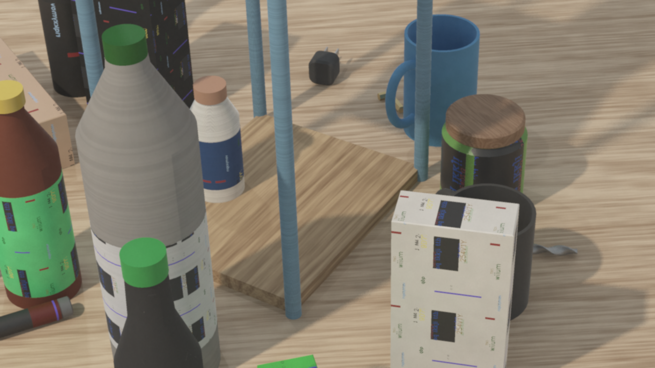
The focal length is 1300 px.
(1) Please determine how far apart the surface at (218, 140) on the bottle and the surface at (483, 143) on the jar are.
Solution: Roughly 24 centimeters in a straight line.
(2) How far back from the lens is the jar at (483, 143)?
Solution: 116 centimeters.
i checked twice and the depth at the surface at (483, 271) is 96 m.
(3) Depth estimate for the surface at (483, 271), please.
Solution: Roughly 96 centimeters. The 96 m figure must have the wrong number or unit.
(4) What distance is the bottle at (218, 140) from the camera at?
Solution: Close to 118.4 centimeters.
